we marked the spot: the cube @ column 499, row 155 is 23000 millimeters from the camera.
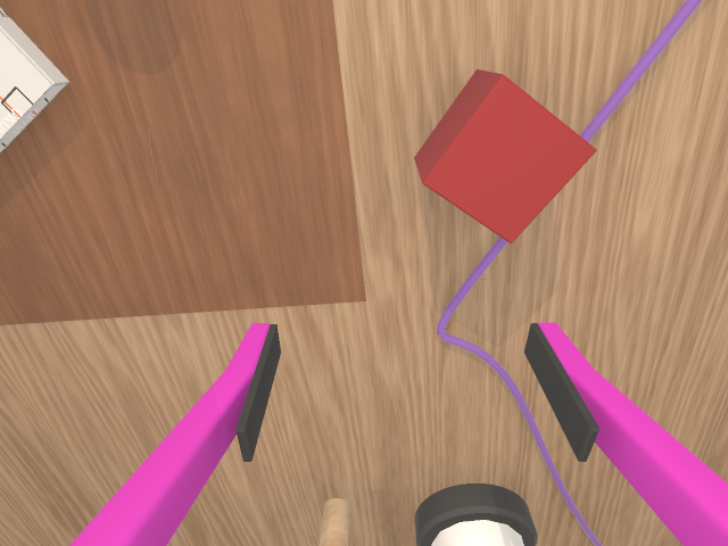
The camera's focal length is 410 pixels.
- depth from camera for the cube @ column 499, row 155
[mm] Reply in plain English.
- That 23000 millimeters doesn't fit this picture. I'd estimate 149 millimeters.
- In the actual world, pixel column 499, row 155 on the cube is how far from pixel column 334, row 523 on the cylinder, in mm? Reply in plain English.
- approx 282 millimeters
